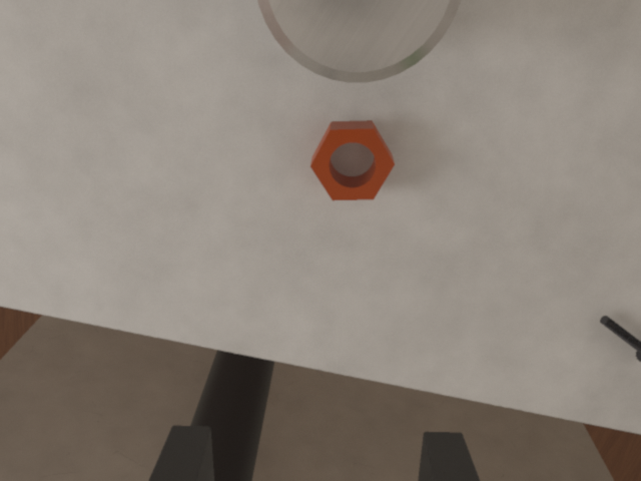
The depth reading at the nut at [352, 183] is 31.8 centimetres.
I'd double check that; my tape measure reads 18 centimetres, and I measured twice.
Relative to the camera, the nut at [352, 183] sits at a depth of 18 centimetres.
